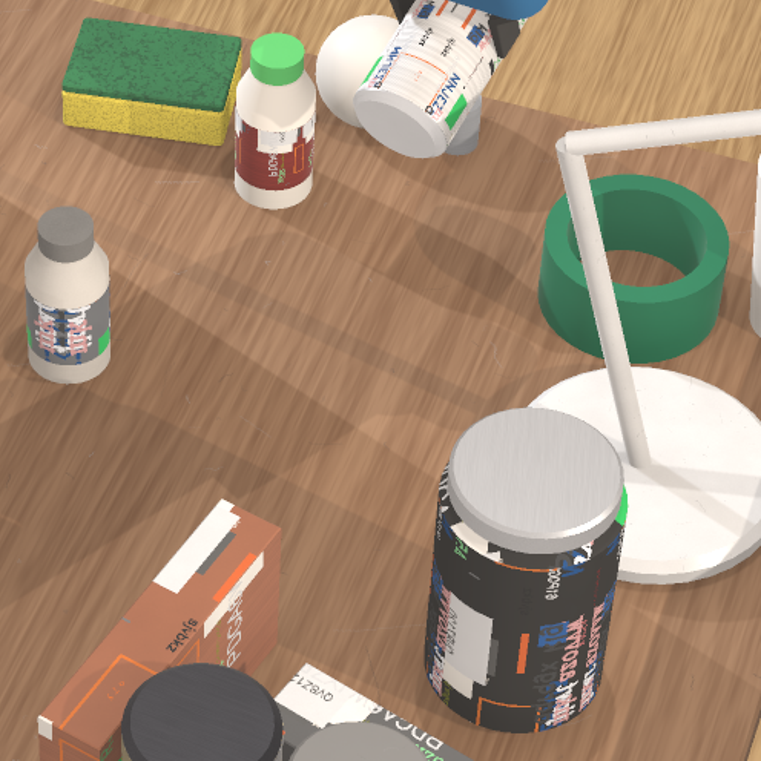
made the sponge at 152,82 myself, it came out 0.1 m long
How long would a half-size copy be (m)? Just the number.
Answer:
0.05
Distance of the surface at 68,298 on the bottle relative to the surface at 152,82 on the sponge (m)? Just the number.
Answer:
0.22
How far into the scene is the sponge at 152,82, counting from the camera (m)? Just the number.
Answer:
1.89
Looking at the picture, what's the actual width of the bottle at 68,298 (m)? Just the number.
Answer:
0.04
